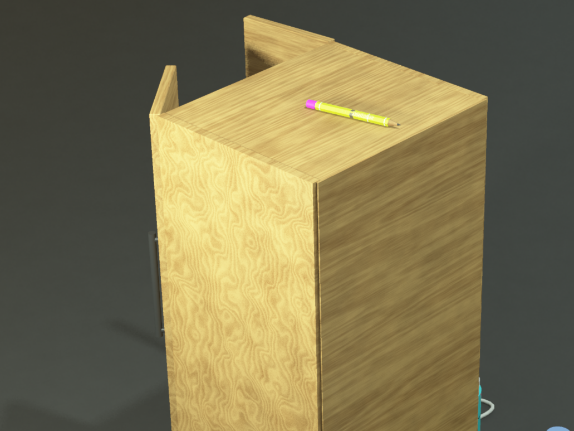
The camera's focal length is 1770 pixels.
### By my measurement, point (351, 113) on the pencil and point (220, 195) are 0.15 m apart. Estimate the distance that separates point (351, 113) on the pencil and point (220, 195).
0.15 m

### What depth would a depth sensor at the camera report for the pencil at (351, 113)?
Roughly 1.72 m

